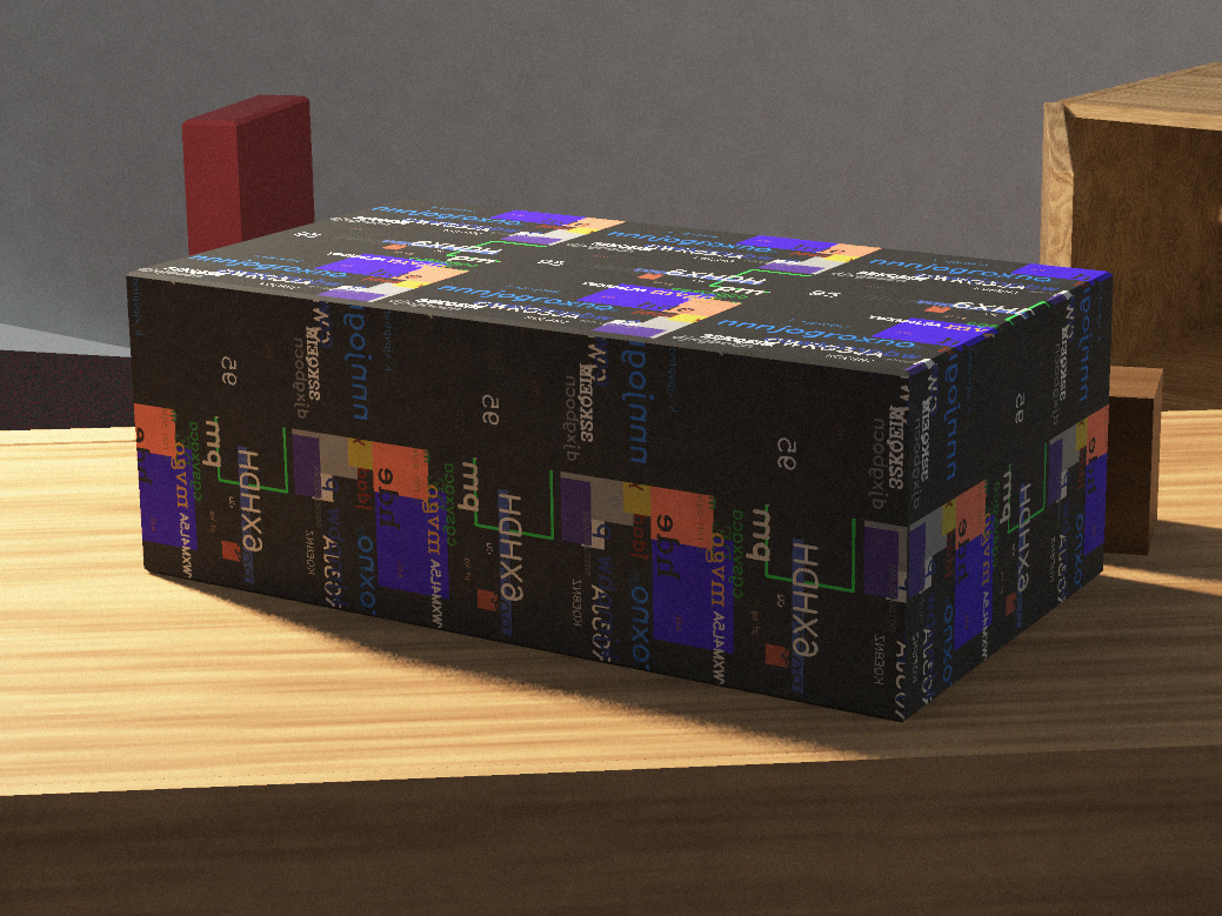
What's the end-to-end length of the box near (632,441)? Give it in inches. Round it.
~8 inches

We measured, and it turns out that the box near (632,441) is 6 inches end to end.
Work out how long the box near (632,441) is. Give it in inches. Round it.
6 inches

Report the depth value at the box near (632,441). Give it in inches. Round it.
~14 inches

